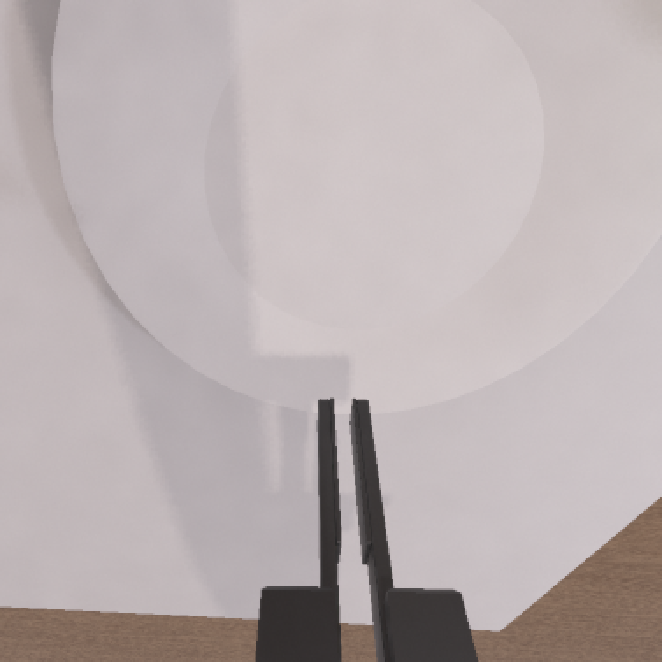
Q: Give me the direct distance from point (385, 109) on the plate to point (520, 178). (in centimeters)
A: about 6.7 cm
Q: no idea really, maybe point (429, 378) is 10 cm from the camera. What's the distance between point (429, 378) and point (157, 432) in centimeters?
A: about 18.8 cm
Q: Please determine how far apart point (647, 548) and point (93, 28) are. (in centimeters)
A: about 274.4 cm
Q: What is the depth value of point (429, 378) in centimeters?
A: about 25.2 cm
